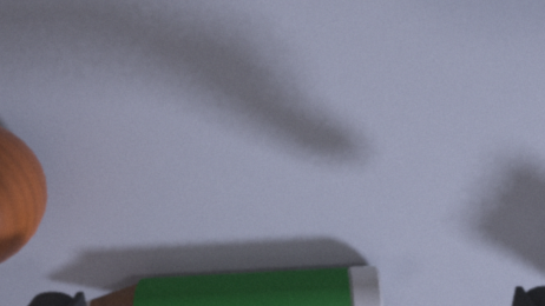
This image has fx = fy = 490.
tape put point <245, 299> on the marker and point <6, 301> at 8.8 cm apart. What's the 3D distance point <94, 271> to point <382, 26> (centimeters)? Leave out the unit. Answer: 12.2
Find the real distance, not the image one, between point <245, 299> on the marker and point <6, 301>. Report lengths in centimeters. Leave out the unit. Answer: 8.8
